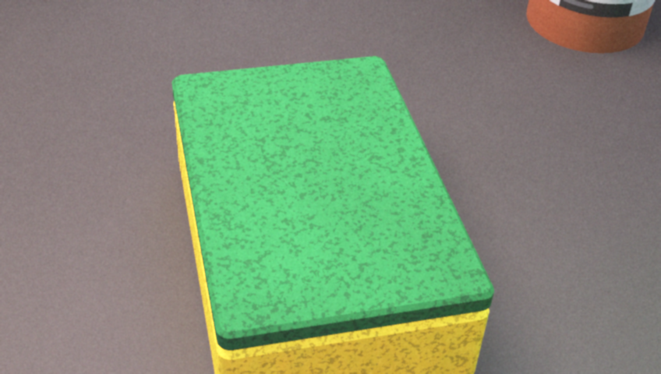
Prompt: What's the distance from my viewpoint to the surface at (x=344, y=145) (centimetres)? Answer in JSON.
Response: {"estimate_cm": 23.5}

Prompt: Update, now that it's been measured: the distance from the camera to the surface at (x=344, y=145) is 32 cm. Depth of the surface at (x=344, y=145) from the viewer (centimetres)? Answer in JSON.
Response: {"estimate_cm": 32}

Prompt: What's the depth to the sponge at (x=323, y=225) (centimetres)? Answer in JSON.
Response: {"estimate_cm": 29}

